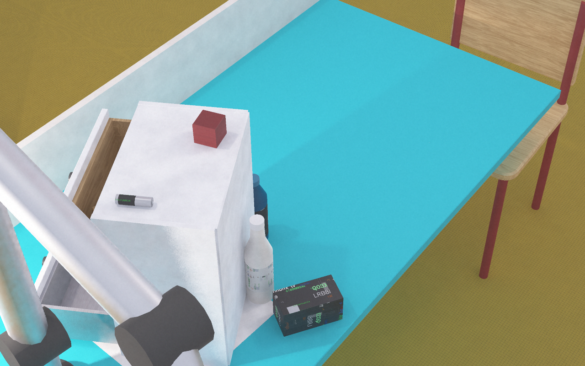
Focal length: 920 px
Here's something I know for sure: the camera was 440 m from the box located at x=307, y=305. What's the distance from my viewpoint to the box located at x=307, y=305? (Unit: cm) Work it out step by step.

440 m can't be right, so I'll go by the picture.
True span ~ 9.7 cm
Opposite edges: (301, 282), (314, 327)
Apparent span = sqrt((314 - 301)**2 + (327 - 282)**2) = 47 px
Distance = focal length * true span / apparent span = 920 * 9.7 / 47 = 189.9 cm
